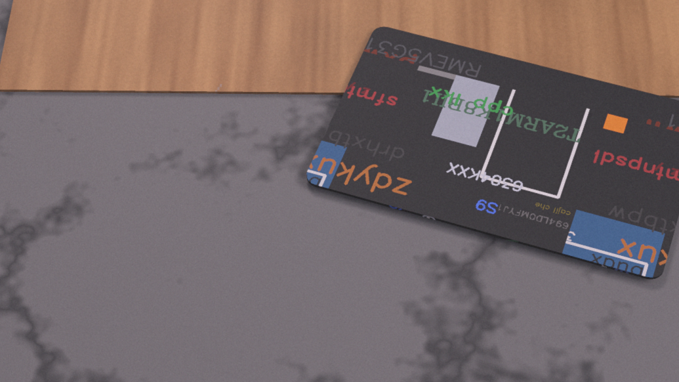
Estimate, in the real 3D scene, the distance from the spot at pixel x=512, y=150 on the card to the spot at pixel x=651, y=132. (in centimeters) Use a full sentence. Measured point to point, the spot at pixel x=512, y=150 on the card and the spot at pixel x=651, y=132 are 3 cm apart.
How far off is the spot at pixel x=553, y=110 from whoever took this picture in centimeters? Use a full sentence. The spot at pixel x=553, y=110 is at a depth of 37 cm.
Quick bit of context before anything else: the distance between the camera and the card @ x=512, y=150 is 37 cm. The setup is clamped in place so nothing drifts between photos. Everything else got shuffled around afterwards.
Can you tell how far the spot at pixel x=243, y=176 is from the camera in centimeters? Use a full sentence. In camera coordinates, the spot at pixel x=243, y=176 has a depth of 37 cm.
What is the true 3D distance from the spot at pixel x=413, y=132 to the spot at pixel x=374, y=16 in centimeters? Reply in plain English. Straight-line distance, the spot at pixel x=413, y=132 to the spot at pixel x=374, y=16: 4 cm.
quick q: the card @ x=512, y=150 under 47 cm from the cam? yes
